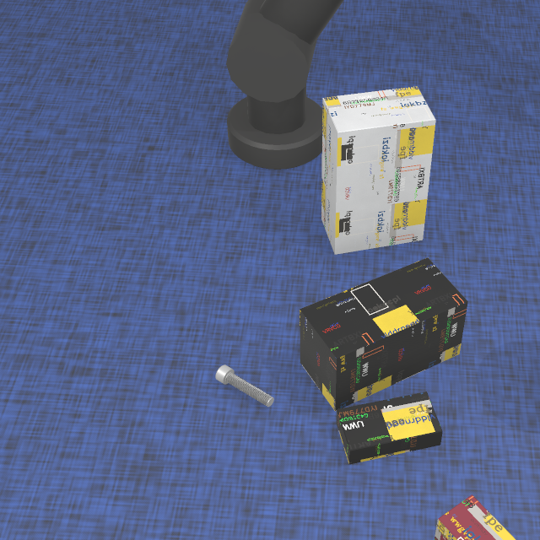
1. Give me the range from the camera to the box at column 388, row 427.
33.4 inches
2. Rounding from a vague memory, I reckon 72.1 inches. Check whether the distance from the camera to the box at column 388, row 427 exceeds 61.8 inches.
no
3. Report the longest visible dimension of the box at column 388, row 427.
3.4 inches
